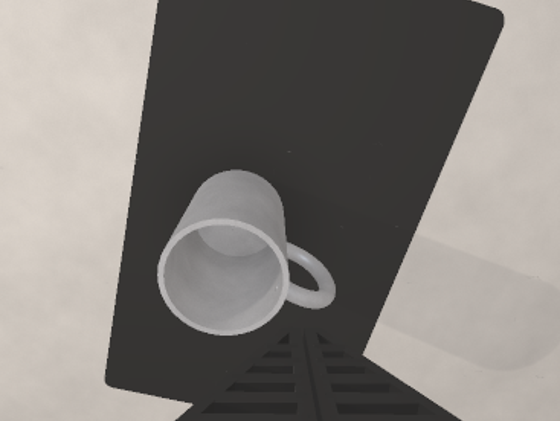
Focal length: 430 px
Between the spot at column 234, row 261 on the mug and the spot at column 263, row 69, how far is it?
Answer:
0.128 meters
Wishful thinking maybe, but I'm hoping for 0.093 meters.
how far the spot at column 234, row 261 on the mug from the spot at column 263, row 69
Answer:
0.128 meters
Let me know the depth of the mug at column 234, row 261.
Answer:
0.303 meters
